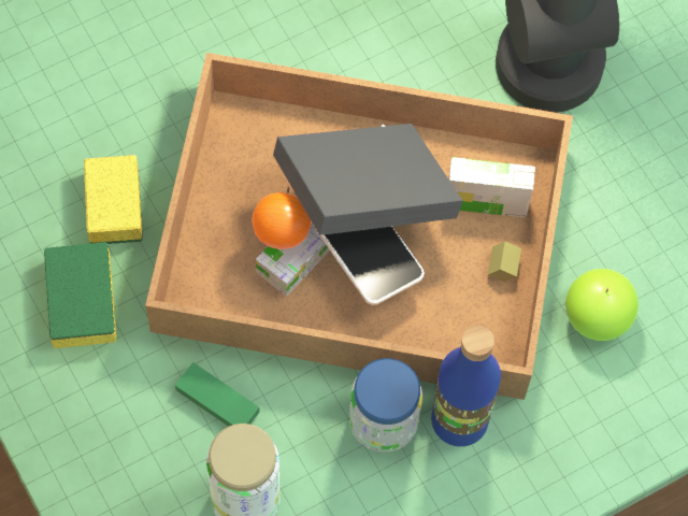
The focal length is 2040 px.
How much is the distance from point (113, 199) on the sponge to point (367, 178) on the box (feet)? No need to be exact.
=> 1 ft
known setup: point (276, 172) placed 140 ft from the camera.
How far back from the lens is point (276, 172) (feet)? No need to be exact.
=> That 140 ft doesn't fit this picture. I'd estimate 7 ft.
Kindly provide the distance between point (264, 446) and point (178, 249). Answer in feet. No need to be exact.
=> 1 ft
